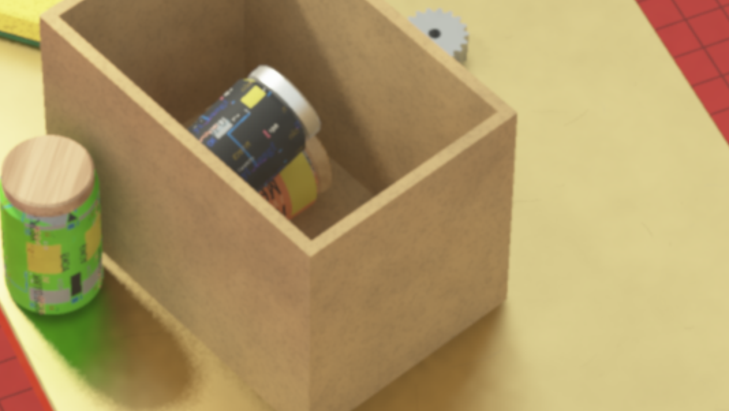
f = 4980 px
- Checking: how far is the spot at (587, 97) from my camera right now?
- roughly 3.89 meters
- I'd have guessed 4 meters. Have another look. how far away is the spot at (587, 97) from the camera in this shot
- roughly 3.89 meters
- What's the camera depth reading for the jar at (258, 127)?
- roughly 3.67 meters
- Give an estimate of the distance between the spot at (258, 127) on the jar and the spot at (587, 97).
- roughly 0.34 meters
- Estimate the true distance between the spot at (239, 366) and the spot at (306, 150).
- roughly 0.18 meters
